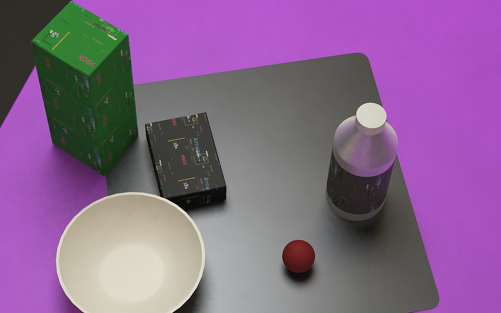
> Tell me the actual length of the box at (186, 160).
~0.1 m.
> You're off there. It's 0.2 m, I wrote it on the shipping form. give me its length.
0.2 m.
